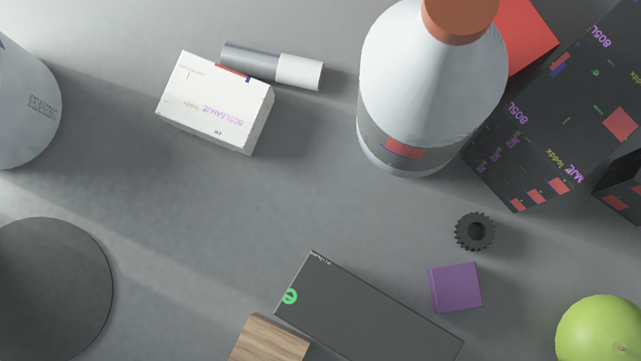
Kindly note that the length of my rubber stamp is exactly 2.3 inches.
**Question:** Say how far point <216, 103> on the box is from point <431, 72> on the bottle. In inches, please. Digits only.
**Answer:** 9

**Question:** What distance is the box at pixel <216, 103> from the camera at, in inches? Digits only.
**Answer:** 24.9

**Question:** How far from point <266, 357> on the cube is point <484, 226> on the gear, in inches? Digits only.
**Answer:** 6.7

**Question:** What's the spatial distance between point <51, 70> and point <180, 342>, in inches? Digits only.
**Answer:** 8.4

